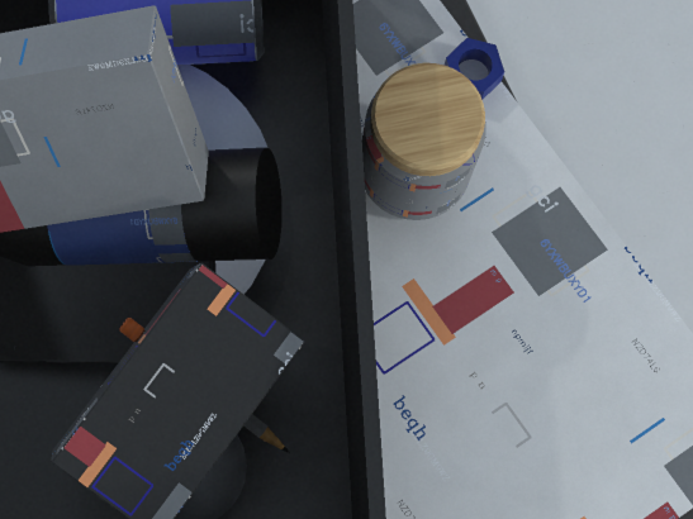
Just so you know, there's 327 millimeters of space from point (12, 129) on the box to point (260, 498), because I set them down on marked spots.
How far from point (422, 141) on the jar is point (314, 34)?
roughly 182 millimeters
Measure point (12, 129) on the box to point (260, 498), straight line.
327 millimeters
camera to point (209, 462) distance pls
roughly 873 millimeters
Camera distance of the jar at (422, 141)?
roughly 991 millimeters
